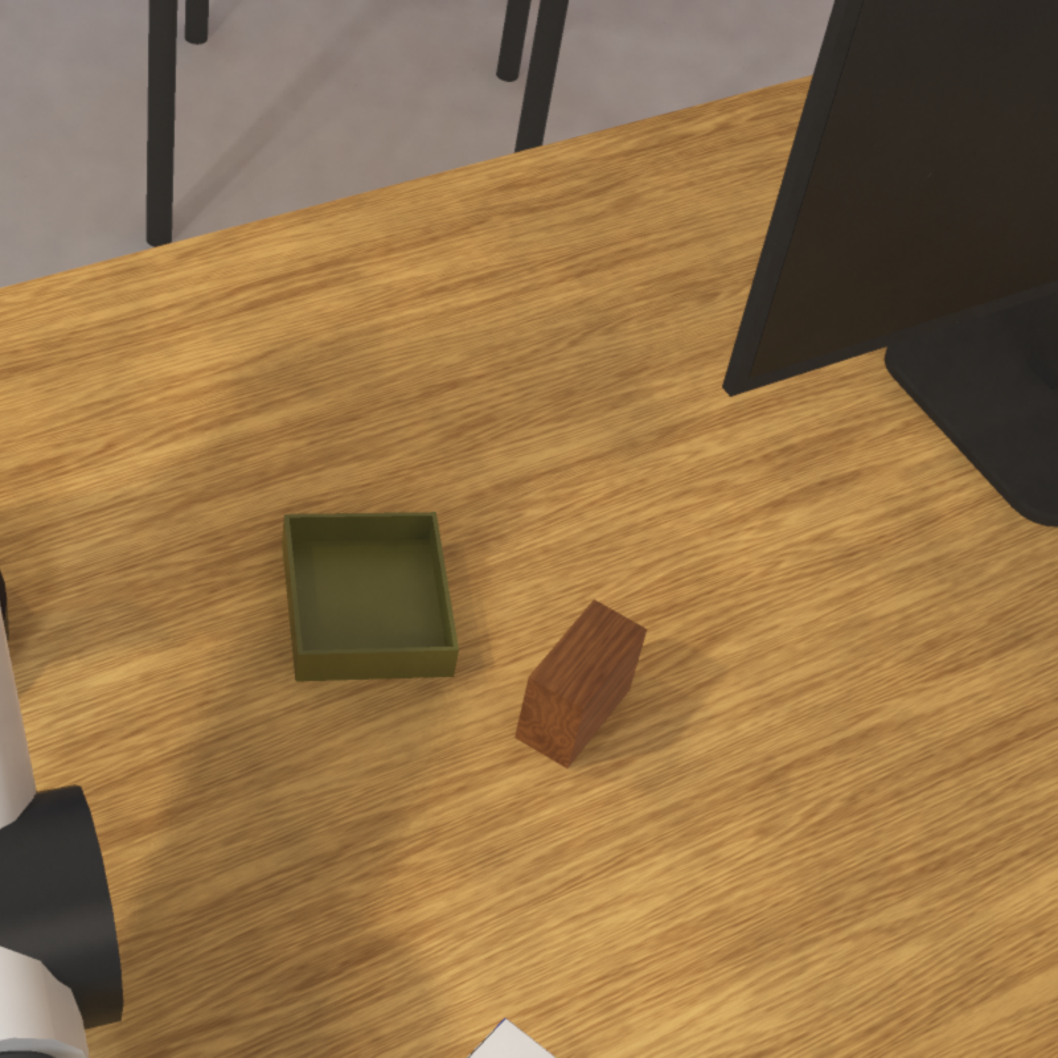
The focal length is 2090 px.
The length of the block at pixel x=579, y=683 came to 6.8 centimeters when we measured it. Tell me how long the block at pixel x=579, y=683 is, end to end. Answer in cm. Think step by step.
True span = 6.8 cm, as given
There's nothing to calculate: the length is 6.8 cm.
